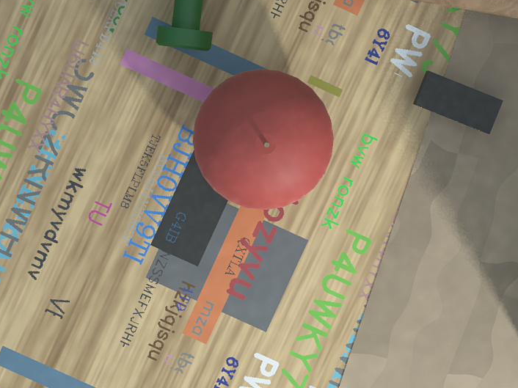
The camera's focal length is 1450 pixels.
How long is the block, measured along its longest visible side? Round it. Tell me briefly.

Around 5 cm long.

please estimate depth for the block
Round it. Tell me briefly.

Close to 80 cm.

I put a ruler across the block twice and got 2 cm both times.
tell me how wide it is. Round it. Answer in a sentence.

You said it's 2 cm.

